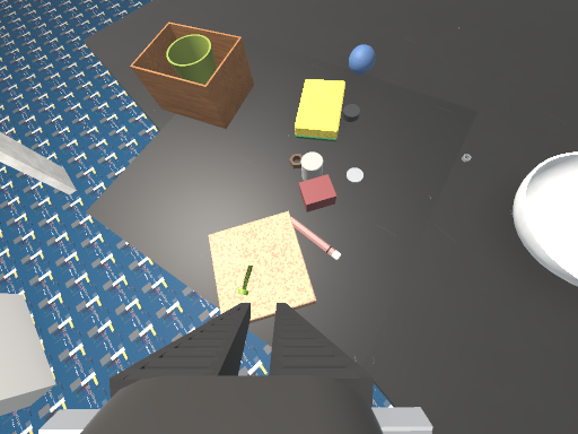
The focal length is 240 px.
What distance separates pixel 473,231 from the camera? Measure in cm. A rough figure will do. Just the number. 31
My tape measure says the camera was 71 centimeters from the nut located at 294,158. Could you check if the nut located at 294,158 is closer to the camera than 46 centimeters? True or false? False.
